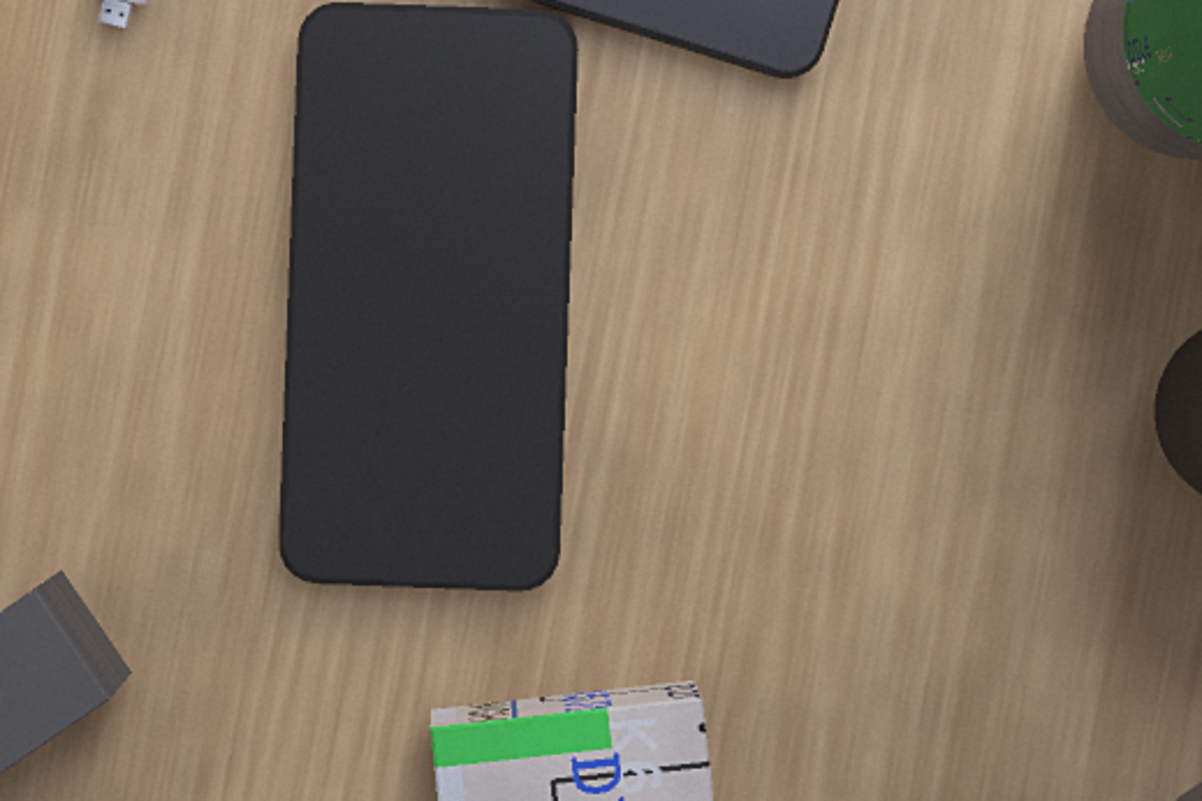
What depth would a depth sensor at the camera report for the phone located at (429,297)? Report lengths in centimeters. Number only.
65.9
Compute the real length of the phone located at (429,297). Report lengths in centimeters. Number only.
15.1
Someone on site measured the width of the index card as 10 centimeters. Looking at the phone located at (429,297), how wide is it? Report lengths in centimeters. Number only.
7.3
